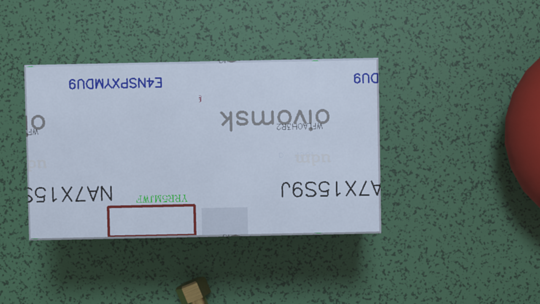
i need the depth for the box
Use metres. 0.389 m
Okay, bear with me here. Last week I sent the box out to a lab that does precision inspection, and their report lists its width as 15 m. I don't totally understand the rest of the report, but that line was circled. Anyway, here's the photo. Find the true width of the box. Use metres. About 0.066 m, going by the photo. Is 15 m a typo?
